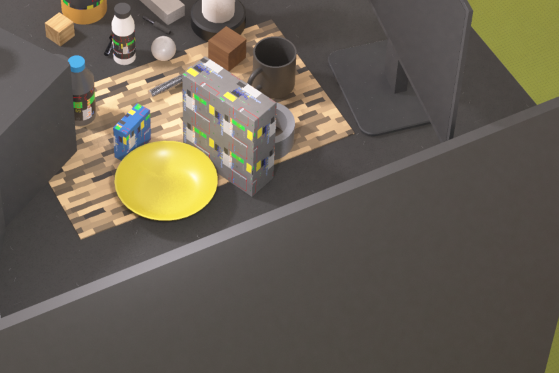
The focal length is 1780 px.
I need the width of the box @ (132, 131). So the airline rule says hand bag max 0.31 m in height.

Around 0.09 m.

